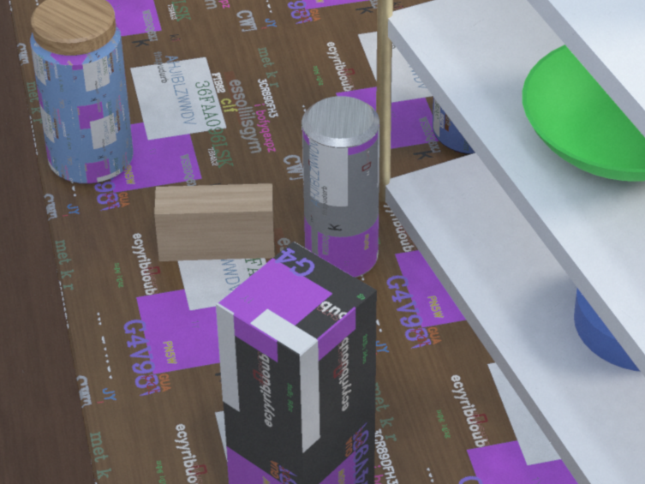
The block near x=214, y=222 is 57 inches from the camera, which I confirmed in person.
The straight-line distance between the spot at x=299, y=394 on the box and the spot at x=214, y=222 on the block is 12.5 inches.
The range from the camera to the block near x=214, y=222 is 57 inches.
